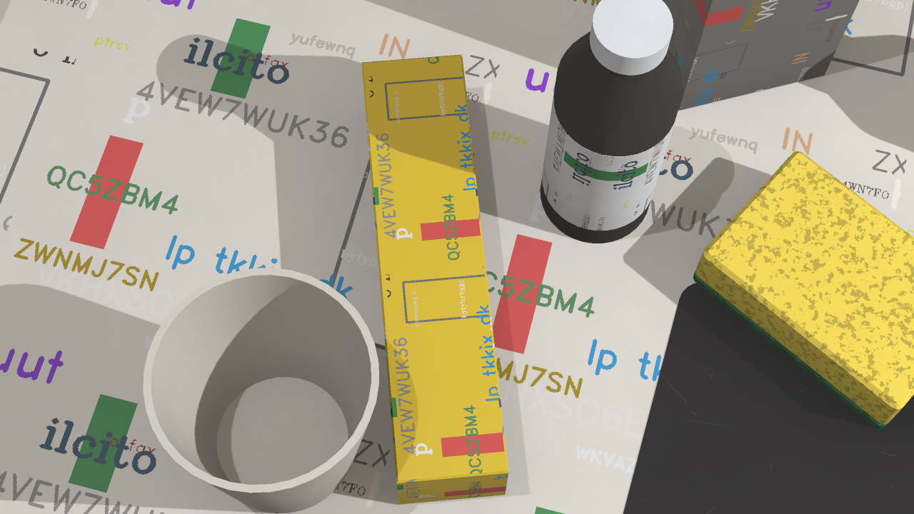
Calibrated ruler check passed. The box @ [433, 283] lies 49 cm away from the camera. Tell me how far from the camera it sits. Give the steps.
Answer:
Distance = 49.0 cm (as stated)
No estimate is needed, so the answer is 49.0 cm.
